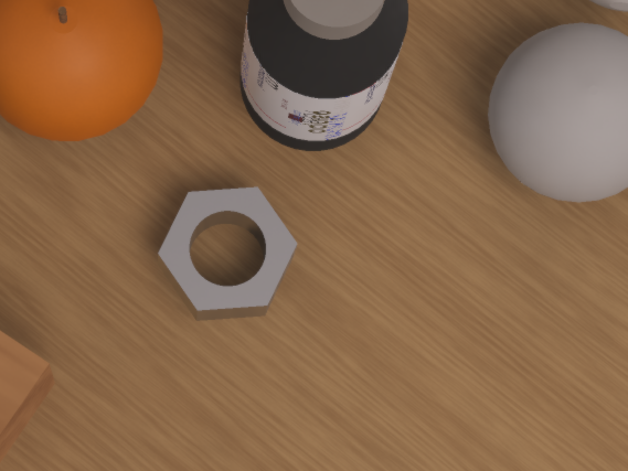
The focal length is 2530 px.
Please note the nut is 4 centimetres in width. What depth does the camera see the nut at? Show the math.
Real size = 4.0 cm (as stated)
Endpoints: (157, 258), (295, 249)
Size in the image = √((295 - 157)² + (258 - 249)²) = 138 px
Distance = focal length × real size / size in the image = 2530 × 4.0 / 138 = 73.3 cm
